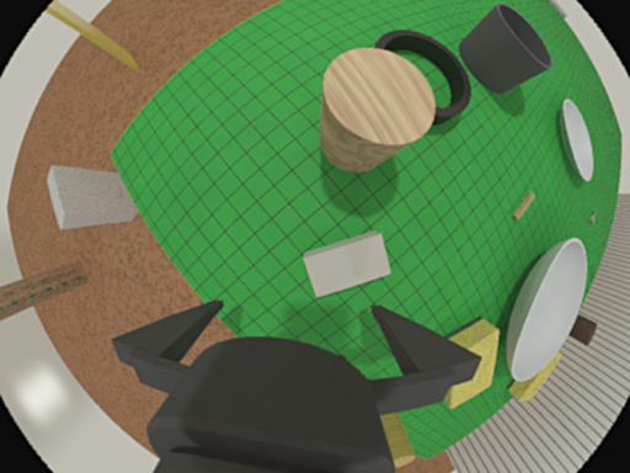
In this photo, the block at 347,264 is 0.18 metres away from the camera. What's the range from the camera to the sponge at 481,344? 0.17 metres
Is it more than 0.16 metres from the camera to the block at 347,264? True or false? true
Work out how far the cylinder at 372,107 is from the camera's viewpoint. 0.1 metres
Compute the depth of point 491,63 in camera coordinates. 0.14 metres
